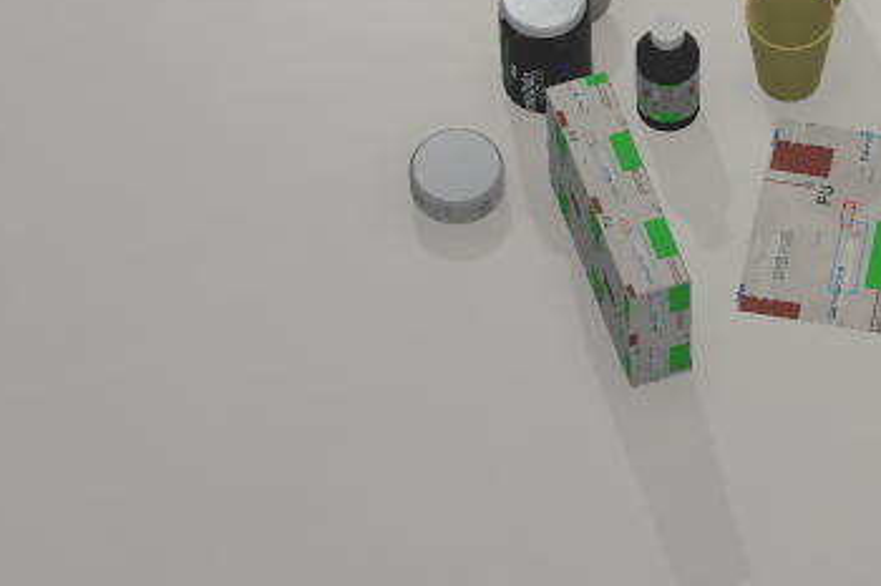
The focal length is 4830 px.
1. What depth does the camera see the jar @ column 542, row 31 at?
It's 429 centimetres away.
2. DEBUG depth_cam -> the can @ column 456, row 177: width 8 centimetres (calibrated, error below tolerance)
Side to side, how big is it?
The answer is 8 centimetres.
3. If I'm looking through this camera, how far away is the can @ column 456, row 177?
It's 415 centimetres away.
